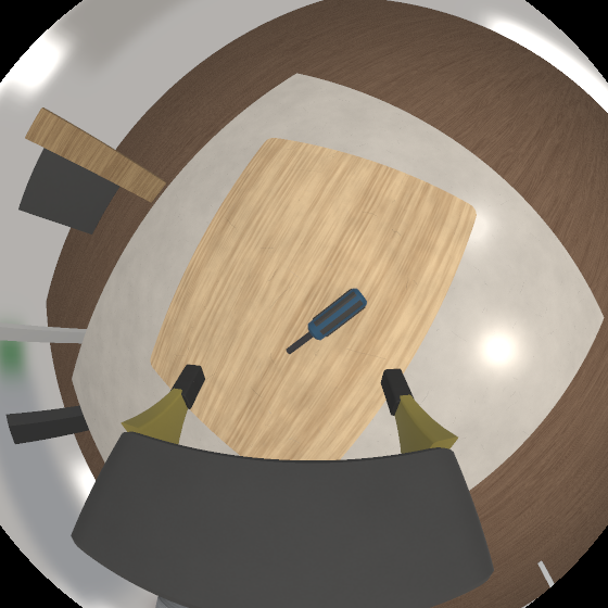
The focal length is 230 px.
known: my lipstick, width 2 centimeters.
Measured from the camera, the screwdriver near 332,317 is 23.3 centimeters away.
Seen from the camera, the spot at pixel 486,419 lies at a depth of 18.9 centimeters.
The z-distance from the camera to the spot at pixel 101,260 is 187.6 centimeters.
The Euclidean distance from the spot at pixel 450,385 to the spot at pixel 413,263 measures 14.2 centimeters.
